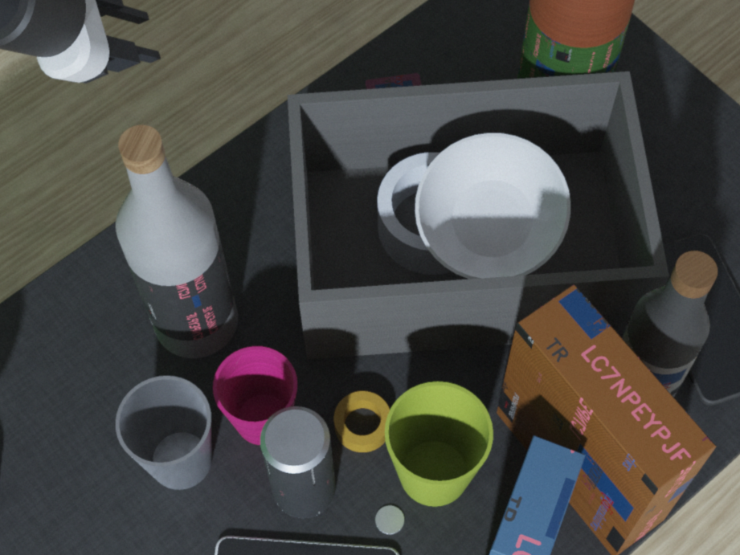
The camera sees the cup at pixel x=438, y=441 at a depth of 1128 mm.
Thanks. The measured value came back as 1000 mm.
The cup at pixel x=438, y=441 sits 1000 mm from the camera.
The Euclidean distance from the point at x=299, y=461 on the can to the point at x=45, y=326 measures 287 mm.
